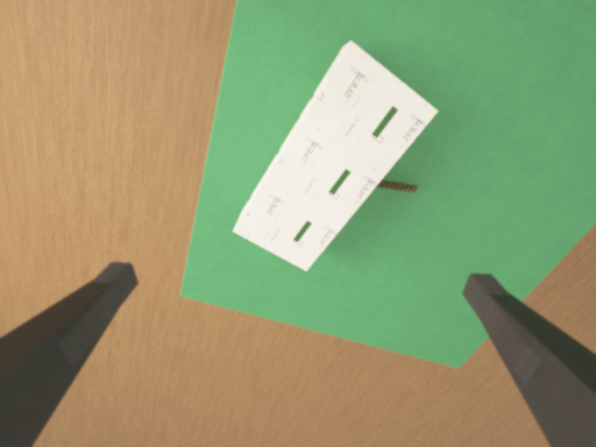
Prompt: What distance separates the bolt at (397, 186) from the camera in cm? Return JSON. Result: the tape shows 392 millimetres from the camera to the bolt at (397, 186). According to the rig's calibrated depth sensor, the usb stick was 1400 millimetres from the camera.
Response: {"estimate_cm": 39.2}

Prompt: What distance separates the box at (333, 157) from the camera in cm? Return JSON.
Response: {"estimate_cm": 32.2}

